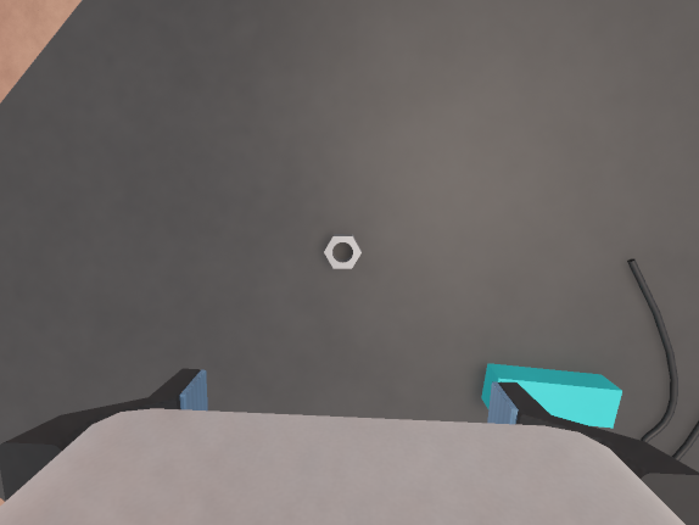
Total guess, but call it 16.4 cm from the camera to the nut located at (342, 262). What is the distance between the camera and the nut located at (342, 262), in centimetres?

37.5 cm

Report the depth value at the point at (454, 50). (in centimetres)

35.1 cm

